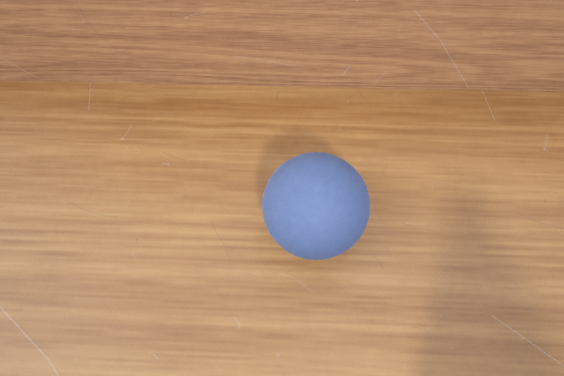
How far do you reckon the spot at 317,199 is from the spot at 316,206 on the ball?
0.4cm

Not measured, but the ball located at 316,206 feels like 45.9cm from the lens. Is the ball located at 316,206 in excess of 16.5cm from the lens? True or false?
true

